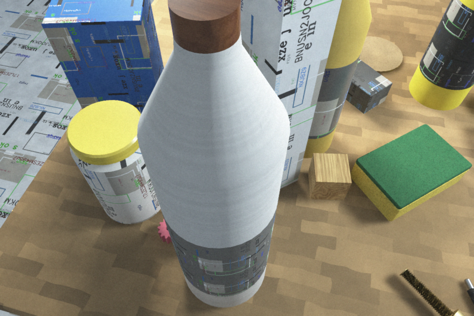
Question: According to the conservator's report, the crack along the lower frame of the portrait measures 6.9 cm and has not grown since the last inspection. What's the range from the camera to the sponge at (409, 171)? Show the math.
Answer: Actual size ≈ 7.9 cm
Edges: (393, 140), (428, 199)
Apparent size = √((428 − 393)² + (199 − 140)²) = 69 px
Focal length ≈ 380 px
Distance from the camera = focal length × actual size / apparent size = 380 × 7.9 / 69 = 43.5 cm
